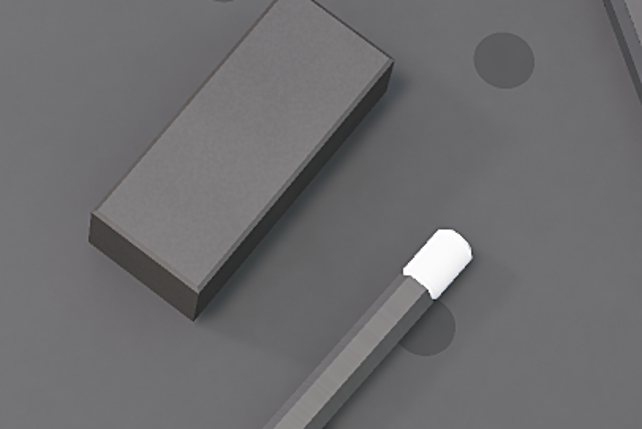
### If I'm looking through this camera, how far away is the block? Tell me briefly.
Somewhere near 69.9 cm.

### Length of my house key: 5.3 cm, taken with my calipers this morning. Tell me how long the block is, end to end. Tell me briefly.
Roughly 6 cm at its longest.

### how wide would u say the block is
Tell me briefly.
Maybe 2.6 cm.

